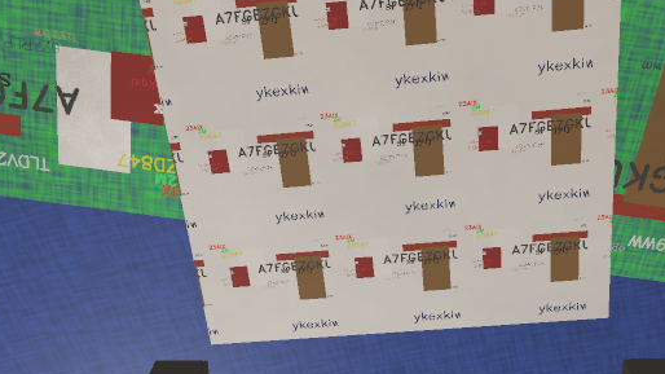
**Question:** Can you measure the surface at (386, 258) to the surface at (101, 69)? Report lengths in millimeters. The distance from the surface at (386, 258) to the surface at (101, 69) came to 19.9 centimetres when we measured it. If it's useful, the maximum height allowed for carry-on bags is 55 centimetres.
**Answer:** The answer is 199 millimeters.

